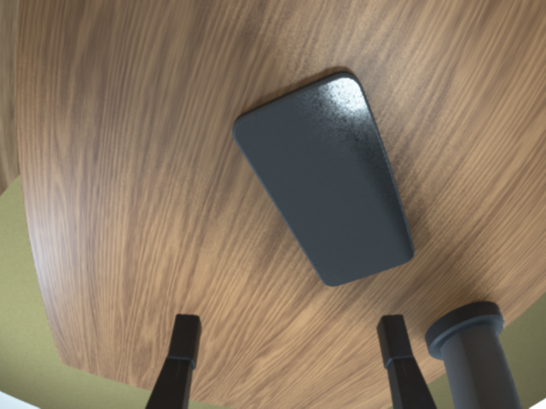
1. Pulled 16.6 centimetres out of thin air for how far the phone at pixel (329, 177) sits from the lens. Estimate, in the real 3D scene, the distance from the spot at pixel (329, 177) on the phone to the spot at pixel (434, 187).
7.6 centimetres
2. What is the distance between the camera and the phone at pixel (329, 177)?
20.1 centimetres
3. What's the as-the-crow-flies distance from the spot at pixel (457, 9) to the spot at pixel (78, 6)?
19.8 centimetres
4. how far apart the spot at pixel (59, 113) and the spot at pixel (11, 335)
249.9 centimetres
